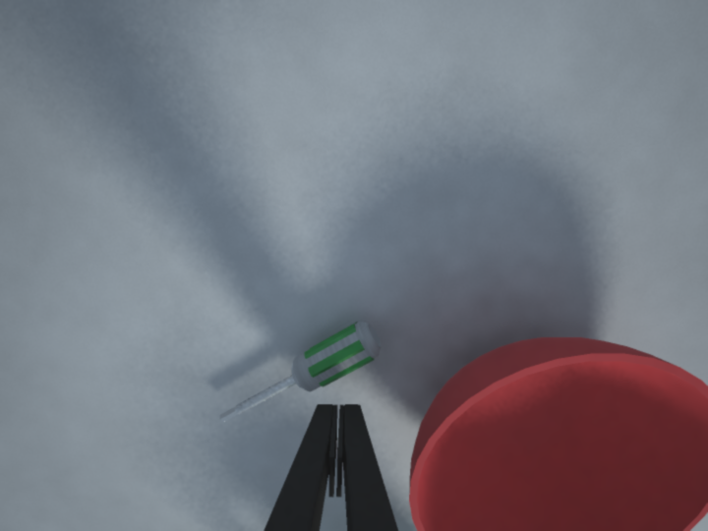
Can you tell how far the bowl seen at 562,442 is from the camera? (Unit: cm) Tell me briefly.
The bowl seen at 562,442 sits about 17 centimetres away.
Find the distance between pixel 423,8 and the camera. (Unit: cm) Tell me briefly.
12 centimetres or so.
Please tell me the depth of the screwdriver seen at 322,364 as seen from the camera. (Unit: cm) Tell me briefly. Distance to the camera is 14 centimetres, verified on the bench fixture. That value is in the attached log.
It's 14 centimetres away.
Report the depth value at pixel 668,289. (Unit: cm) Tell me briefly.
15 centimetres from the camera.
